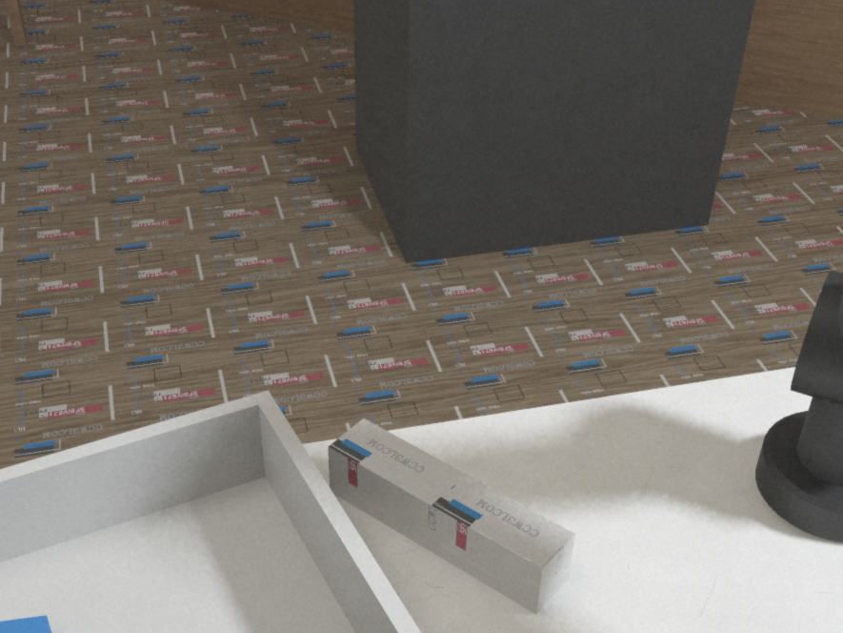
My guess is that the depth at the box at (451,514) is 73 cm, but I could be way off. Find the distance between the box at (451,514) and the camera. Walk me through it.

Actual span ≈ 19.3 cm
Edge pixels: (334, 442), (566, 580)
Span in pixels = sqrt((566 - 334)^2 + (580 - 442)^2) = 270 px
Focal length ≈ 1150 px
Depth = focal length * actual span / span in pixels = 1150 * 19.3 / 270 = 82.2 cm
